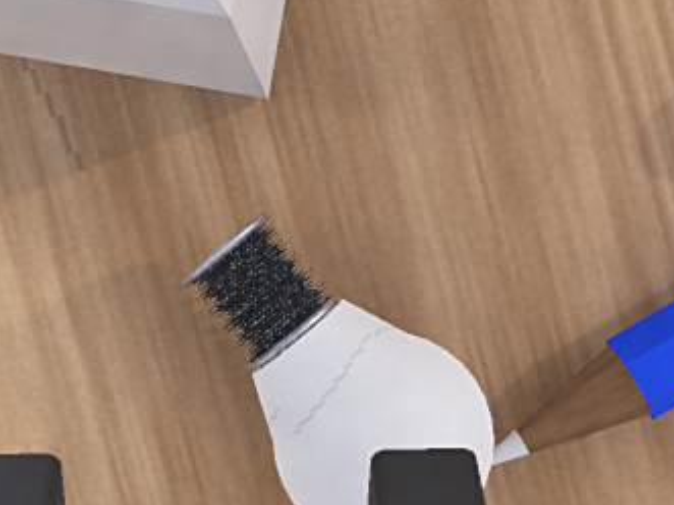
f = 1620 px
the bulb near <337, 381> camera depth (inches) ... 6.2
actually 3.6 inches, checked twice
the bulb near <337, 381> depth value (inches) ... 3.6
